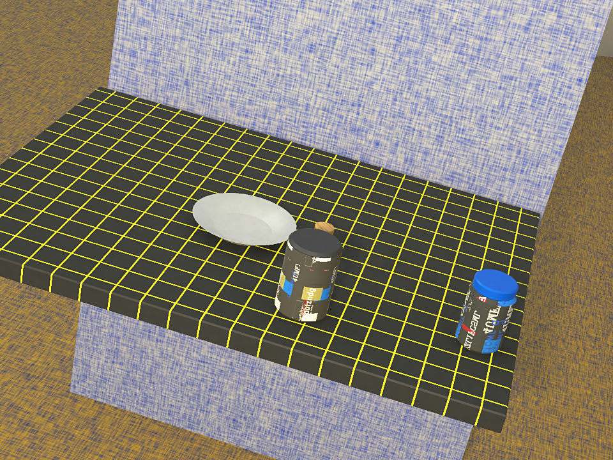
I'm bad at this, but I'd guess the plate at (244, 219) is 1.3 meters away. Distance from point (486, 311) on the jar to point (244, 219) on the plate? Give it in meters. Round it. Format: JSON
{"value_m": 0.4}
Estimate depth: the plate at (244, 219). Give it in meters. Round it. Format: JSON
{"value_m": 1.8}
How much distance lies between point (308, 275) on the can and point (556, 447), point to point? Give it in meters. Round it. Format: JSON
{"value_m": 1.4}
